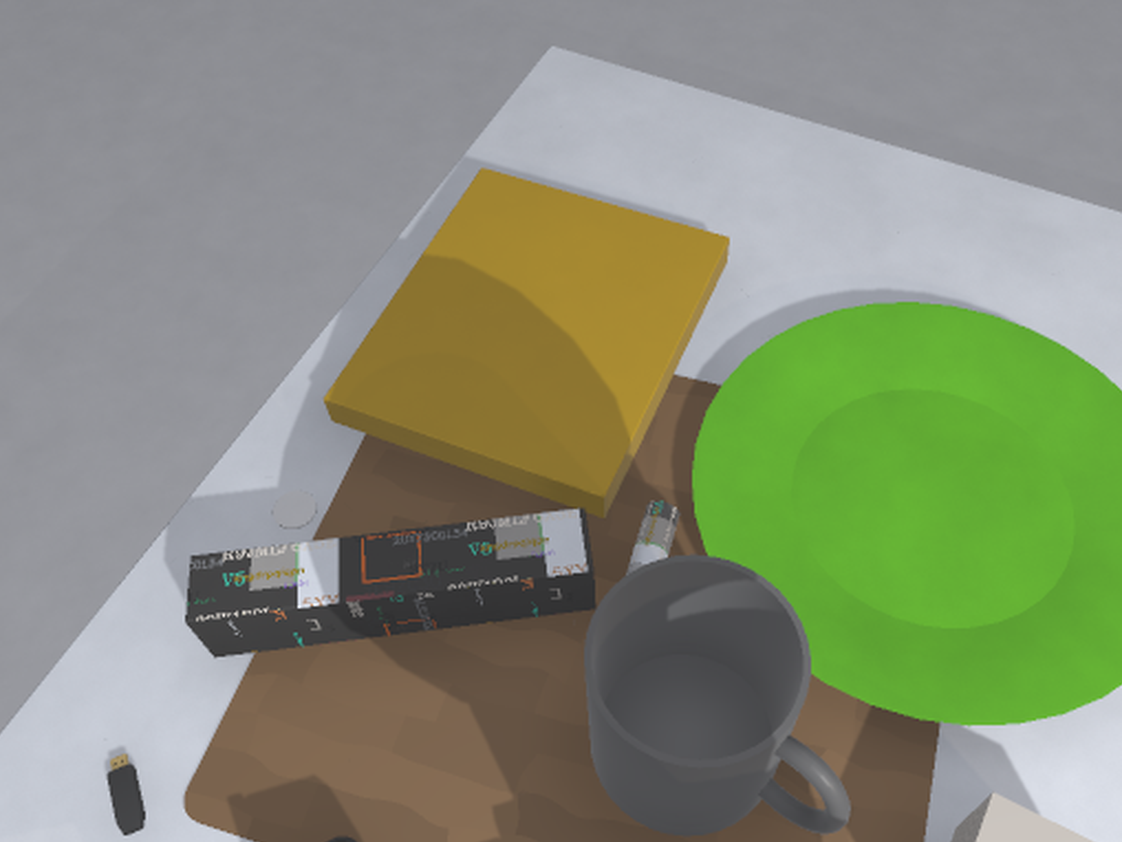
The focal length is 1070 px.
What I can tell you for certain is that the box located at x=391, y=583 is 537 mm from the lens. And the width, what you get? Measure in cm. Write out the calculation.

Depth = 53.7 cm (your figure)
Edge pixels: (382, 534), (394, 633)
Span in the image = √((394 − 382)² + (633 − 534)²) = 100 px
Actual span = depth × span in the image ÷ focal length = 53.7 × 100 ÷ 1070 = 5.0 cm
